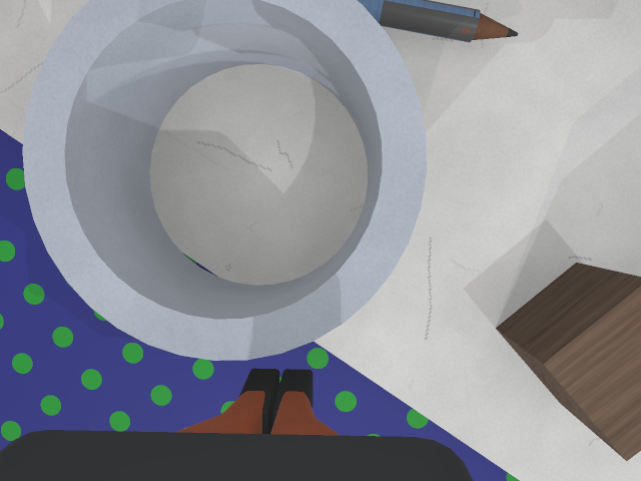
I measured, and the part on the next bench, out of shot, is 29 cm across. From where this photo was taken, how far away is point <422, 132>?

Around 10.1 cm.

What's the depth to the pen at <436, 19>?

Around 13.7 cm.

